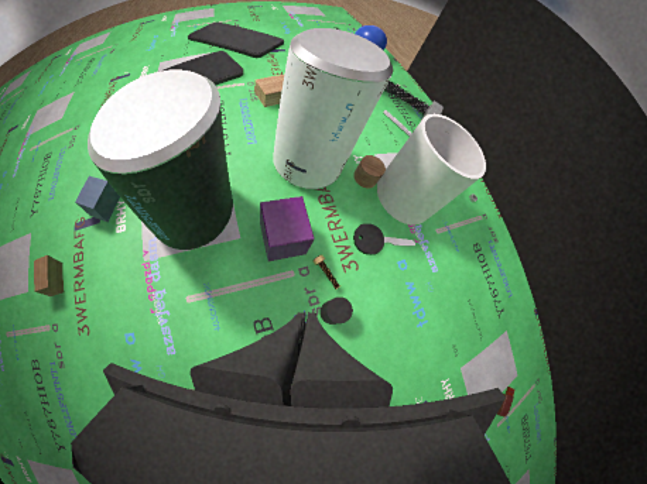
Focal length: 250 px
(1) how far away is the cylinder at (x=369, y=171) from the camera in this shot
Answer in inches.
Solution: Approx. 8.6 in
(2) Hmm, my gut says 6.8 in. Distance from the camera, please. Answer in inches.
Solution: Approx. 8.6 in
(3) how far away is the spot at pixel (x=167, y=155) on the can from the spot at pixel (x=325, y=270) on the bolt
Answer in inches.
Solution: Approx. 5.4 in
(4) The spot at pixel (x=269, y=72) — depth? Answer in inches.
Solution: Approx. 10.7 in
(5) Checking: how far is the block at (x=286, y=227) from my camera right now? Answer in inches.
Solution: Approx. 6.5 in
